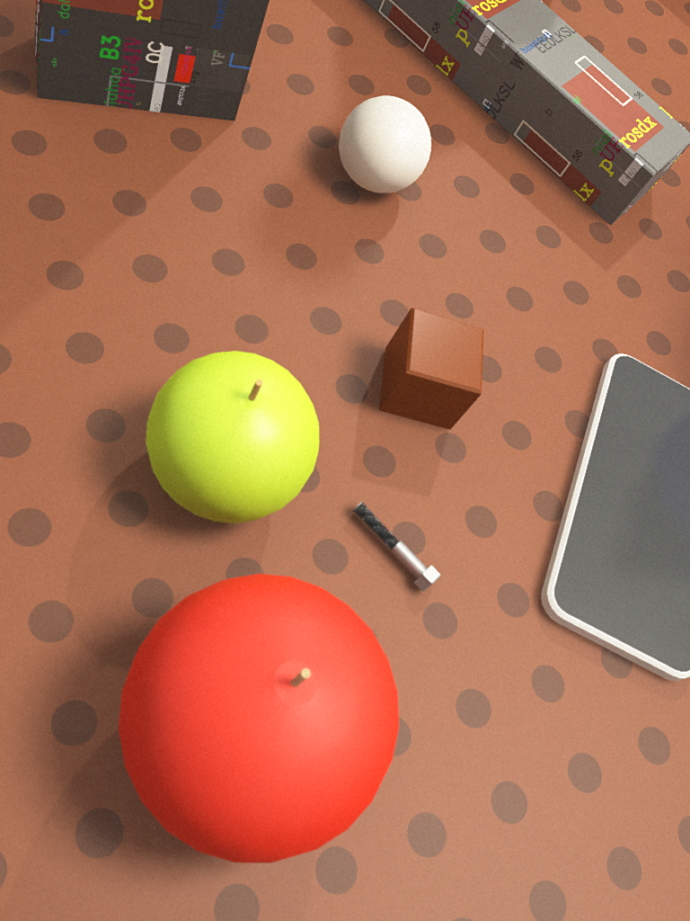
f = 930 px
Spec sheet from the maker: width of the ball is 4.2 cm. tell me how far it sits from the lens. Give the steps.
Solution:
True size = 4.2 cm (as stated)
Endpoints: (351, 178), (418, 111)
Apparent size = √((418 − 351)² + (178 − 111)²) = 95 px
Distance = focal length × true size / apparent size = 930 × 4.2 / 95 = 41.1 cm
